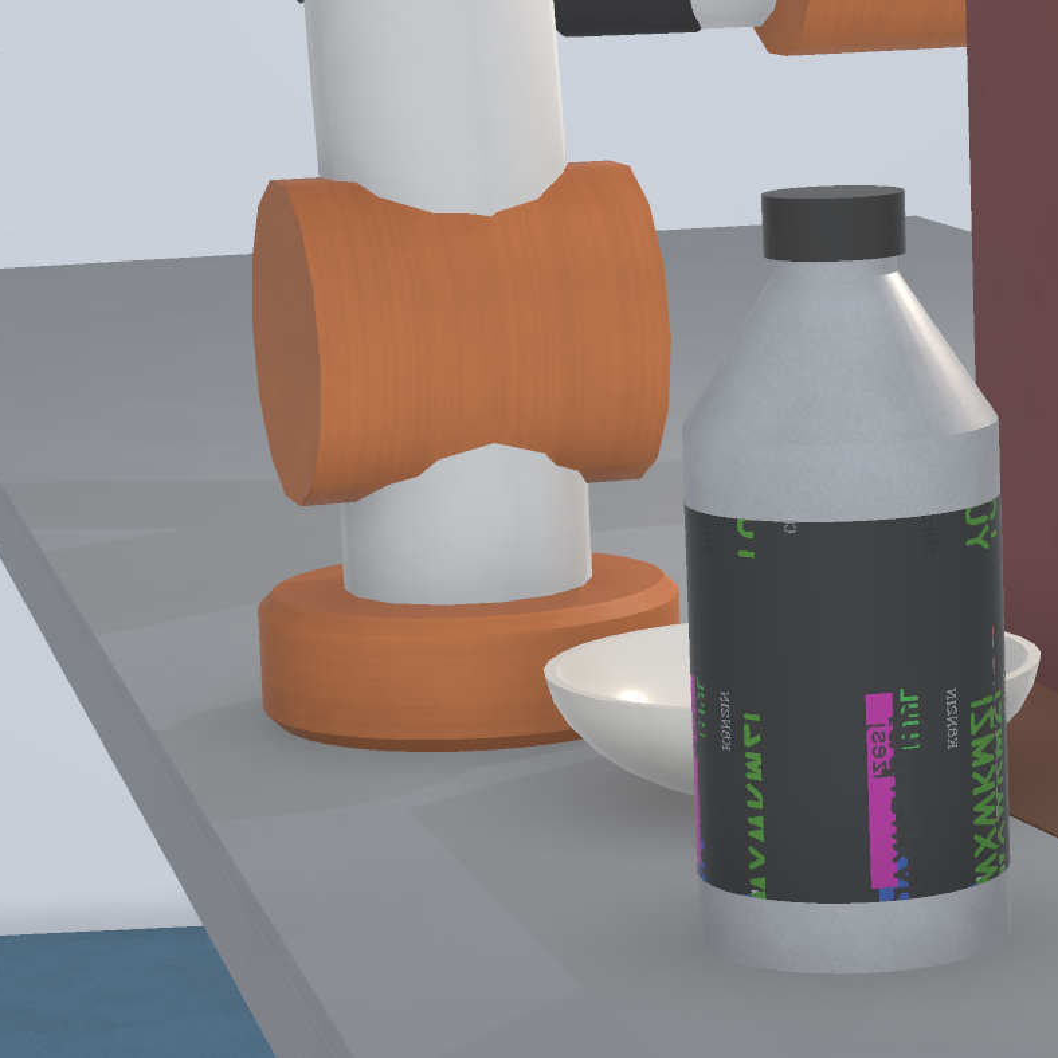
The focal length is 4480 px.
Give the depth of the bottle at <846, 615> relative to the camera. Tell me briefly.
Roughly 91.3 cm from the viewpoint.

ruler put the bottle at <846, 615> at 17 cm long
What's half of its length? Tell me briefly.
That comes to 8.5 cm.

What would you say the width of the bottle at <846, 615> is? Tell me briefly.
6.9 cm

